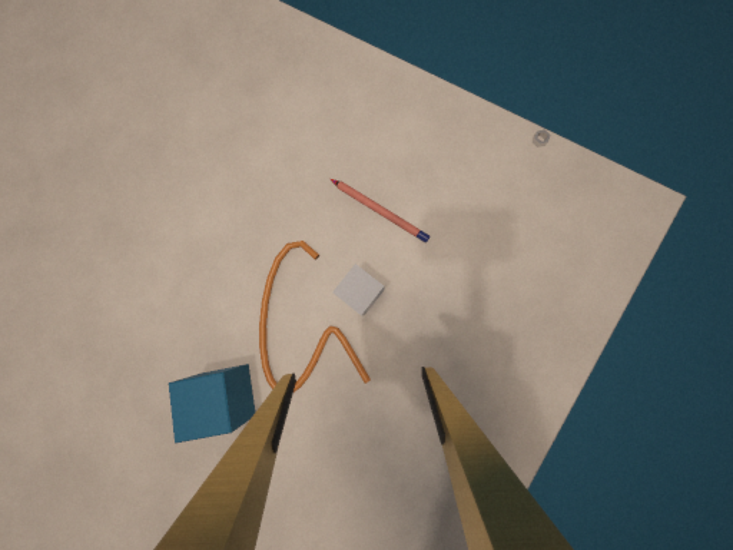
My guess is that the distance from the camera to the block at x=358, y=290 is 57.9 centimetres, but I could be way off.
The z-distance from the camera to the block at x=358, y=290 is 26.8 centimetres.
